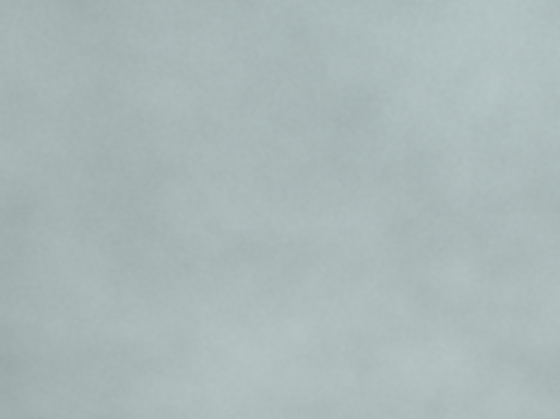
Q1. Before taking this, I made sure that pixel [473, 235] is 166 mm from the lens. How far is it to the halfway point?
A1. That would be 83 mm.

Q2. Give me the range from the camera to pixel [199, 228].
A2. Depth: 173 mm.

